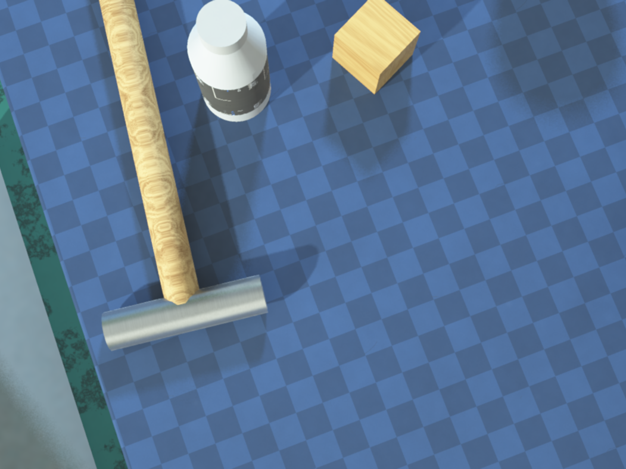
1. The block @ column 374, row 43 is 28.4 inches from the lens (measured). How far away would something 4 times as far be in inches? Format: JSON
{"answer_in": 113.6}
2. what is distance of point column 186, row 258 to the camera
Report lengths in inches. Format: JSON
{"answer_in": 28.2}
